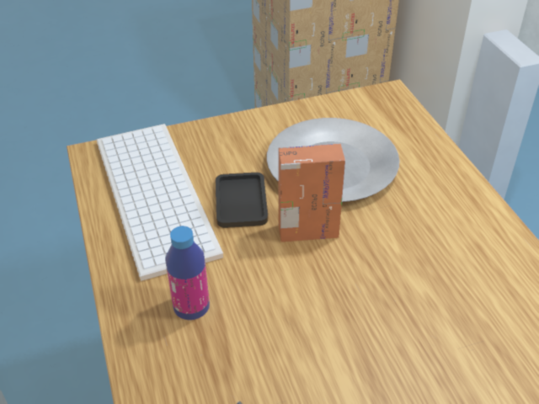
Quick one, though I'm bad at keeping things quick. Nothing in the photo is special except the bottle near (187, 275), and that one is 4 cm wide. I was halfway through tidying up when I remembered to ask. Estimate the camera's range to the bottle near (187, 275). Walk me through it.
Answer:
Physical size = 4.0 cm, as given
Edge pixels: (167, 275), (205, 270)
Apparent size = sqrt((205 - 167)^2 + (275 - 270)^2) = 38 px
Focal length: about 680 px
Distance = focal length * physical size / apparent size = 680 * 4.0 / 38 = 71.6 cm
